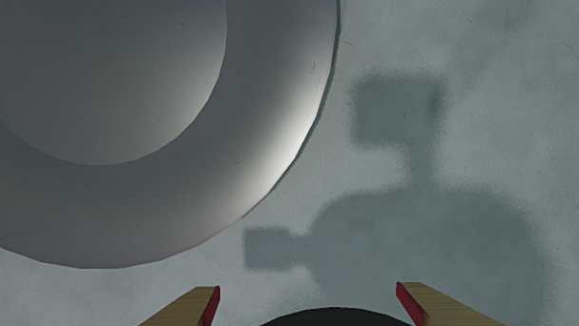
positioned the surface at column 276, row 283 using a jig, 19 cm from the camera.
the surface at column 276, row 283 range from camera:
19 cm
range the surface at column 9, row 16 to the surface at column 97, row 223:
12.2 cm
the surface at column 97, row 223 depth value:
18.3 cm
